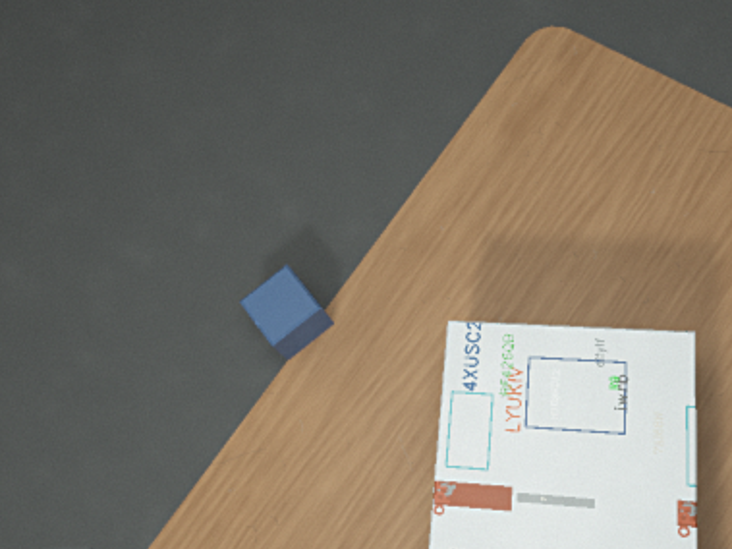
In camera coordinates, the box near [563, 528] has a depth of 37 centimetres.
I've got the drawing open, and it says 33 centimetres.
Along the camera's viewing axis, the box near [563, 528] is 33 centimetres out.
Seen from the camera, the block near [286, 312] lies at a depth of 40 centimetres.
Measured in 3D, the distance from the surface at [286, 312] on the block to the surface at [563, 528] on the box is 15 centimetres.
